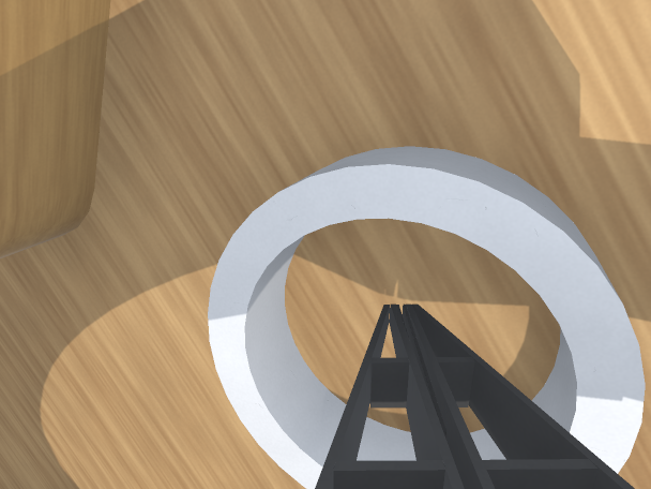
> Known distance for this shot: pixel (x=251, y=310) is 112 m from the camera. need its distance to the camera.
It looks closer to 112 mm, so I'd double-check that 112 m.
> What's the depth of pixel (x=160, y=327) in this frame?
approx. 159 mm
